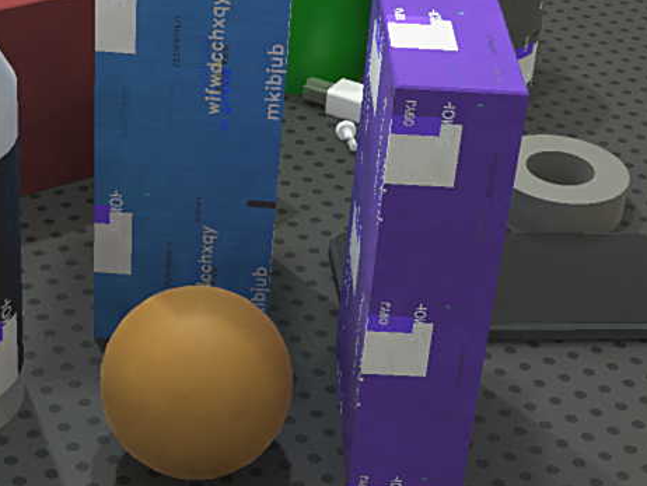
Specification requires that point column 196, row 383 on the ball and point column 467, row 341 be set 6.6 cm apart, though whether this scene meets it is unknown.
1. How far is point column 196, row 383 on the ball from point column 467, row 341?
about 8.9 cm
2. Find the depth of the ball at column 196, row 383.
about 49.7 cm
